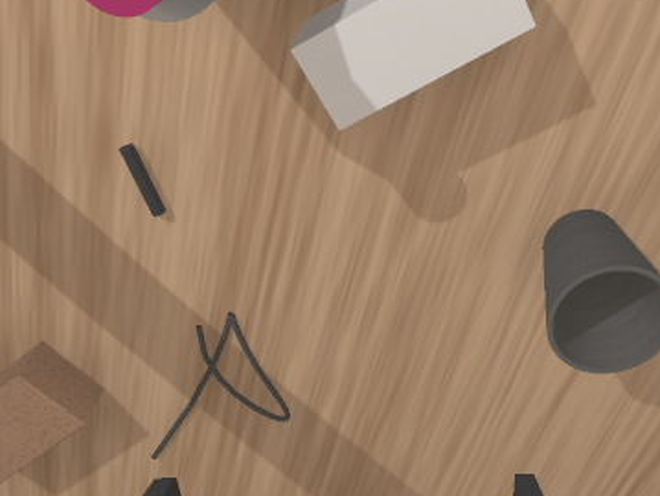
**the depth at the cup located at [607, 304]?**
about 0.413 m

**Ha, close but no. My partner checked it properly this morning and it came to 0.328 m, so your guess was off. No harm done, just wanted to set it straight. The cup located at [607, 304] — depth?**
0.328 m

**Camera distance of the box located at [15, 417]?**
about 0.386 m

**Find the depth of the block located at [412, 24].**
about 0.264 m

